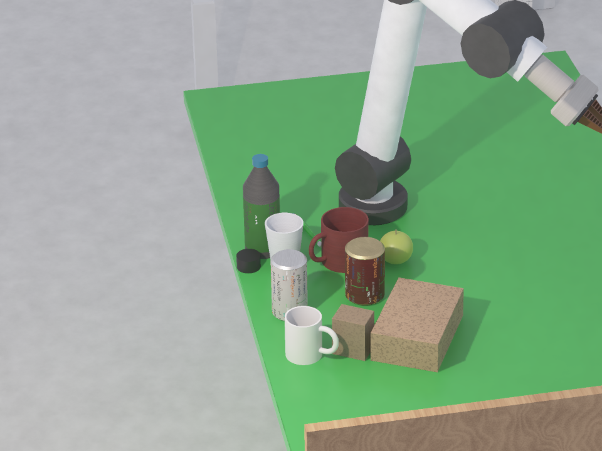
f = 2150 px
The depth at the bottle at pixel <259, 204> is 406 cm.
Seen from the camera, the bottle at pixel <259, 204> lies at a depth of 406 cm.
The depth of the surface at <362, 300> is 398 cm.
